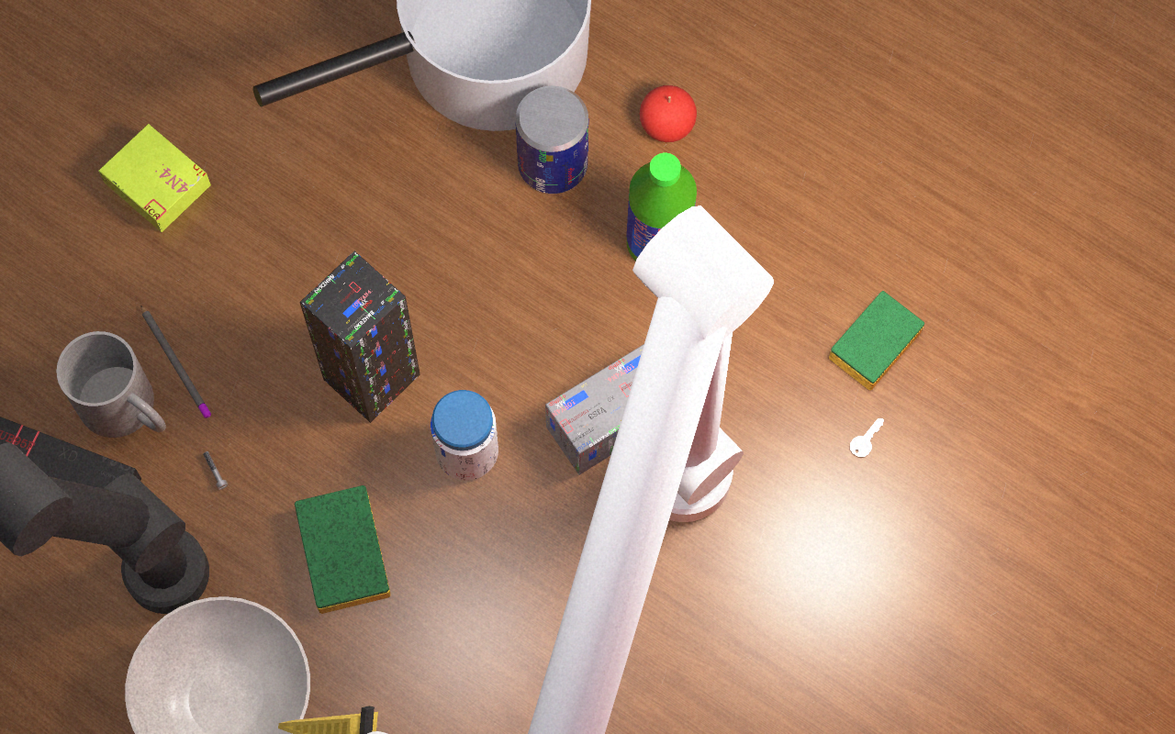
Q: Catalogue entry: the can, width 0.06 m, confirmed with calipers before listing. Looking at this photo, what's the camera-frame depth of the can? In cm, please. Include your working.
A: Actual size: about 6.0 cm (your figure)
Opposite edges: (517, 139), (587, 139)
Size in pixels = 587 - 517 = 70 px
Focal length: about 2230 px
Depth = focal length * actual size / size in pixels = 2230 * 6.0 / 70 = 191.1 cm
